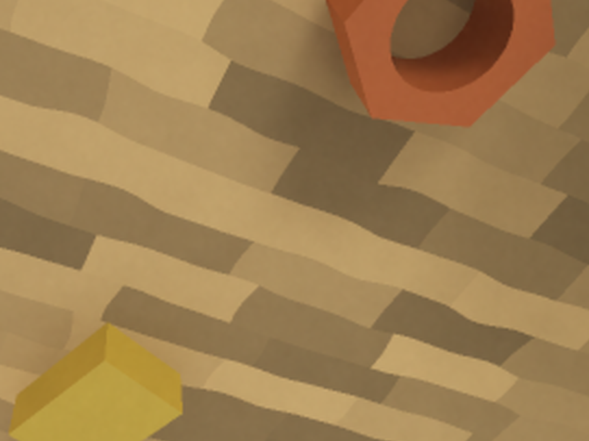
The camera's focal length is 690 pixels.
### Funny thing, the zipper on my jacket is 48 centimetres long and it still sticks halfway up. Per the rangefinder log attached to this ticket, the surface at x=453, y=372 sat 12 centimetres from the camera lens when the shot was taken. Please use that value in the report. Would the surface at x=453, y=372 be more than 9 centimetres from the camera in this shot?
yep

